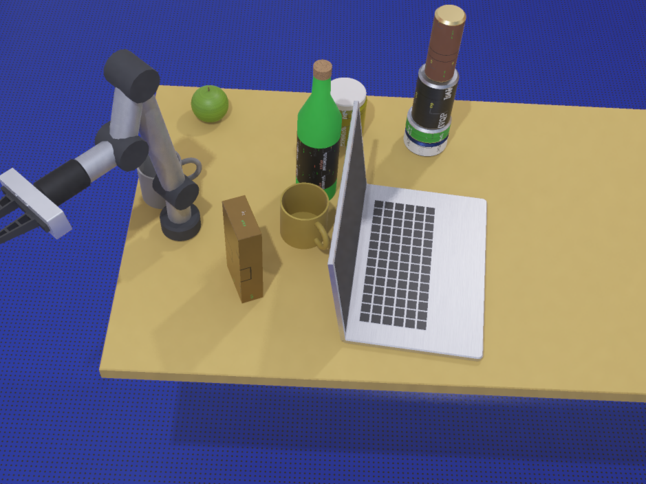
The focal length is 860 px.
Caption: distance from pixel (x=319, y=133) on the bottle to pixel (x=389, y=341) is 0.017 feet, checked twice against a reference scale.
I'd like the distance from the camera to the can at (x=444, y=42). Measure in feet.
4.8 feet
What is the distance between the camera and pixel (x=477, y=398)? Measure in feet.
7.2 feet
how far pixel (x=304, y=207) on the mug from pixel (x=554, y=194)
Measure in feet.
1.6 feet
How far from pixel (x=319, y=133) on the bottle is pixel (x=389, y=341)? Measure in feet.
I think there's been a mix-up: it looks like 1.2 feet, not 0.017 feet.
